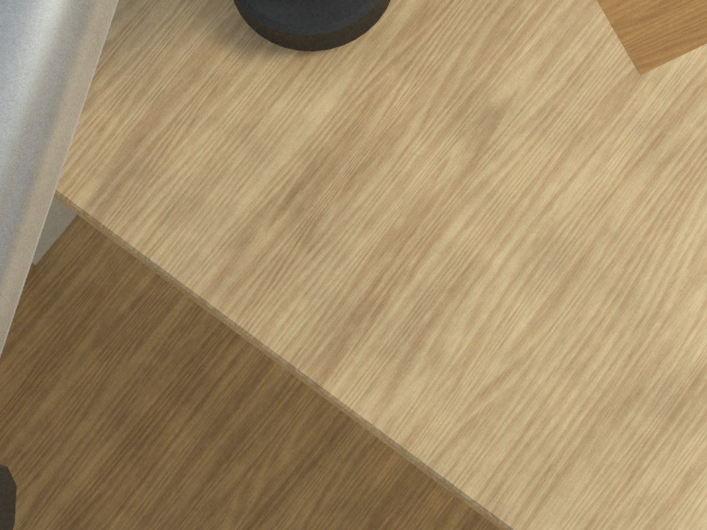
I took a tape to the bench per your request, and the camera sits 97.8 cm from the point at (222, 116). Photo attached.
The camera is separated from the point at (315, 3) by 95.9 cm.
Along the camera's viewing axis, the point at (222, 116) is 97.8 cm out.
